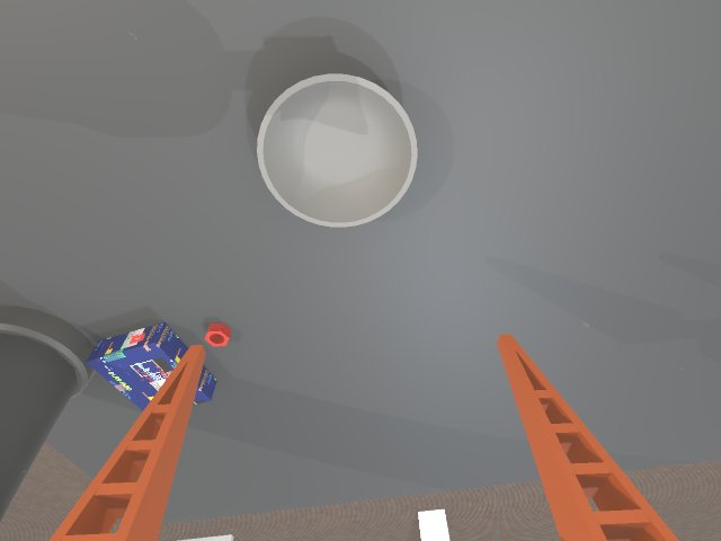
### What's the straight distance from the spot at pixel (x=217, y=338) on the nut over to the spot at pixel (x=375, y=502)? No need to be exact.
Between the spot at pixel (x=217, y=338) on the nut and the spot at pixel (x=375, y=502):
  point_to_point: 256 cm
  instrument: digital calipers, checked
256 cm

